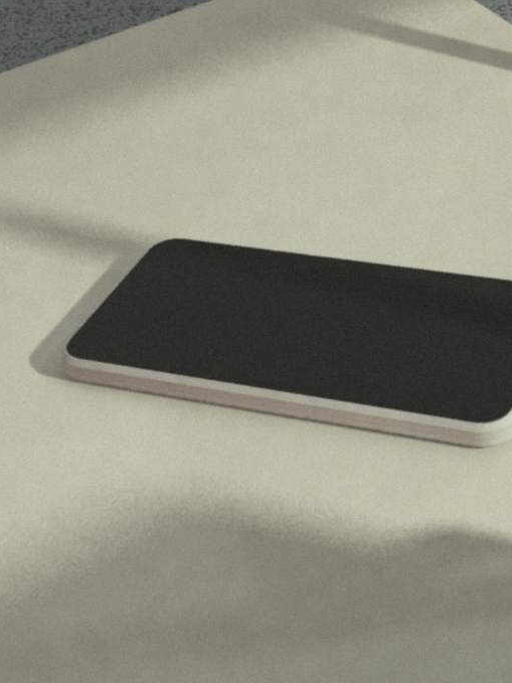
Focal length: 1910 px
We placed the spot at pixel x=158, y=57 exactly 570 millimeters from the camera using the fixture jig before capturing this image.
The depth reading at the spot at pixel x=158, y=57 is 570 millimeters.
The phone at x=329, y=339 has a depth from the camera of 425 millimeters.
